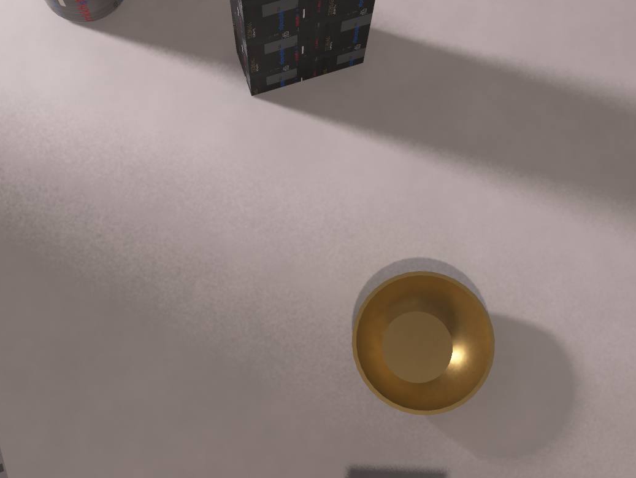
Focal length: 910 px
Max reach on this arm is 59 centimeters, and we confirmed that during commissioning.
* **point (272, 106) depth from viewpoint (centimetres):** 70
